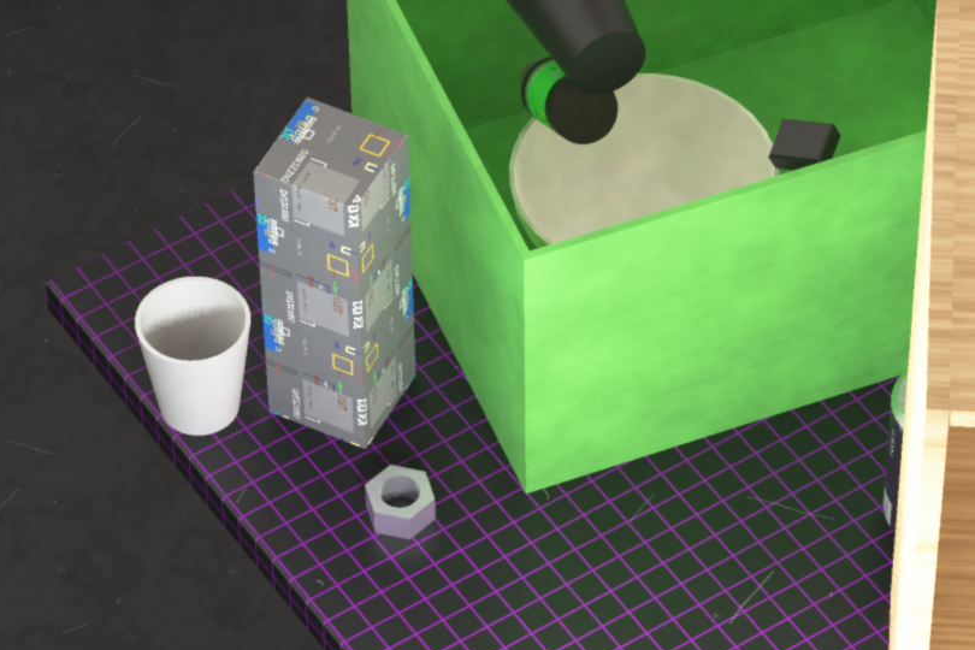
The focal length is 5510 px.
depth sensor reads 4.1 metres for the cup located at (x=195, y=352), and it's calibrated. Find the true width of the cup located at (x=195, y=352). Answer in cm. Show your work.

Distance = 410.0 cm (your figure)
Edge pixels: (145, 356), (244, 356)
Span in pixels = 244 - 145 = 99 px
Real span = distance * span in pixels / focal length = 410.0 * 99 / 5510 = 7.4 cm
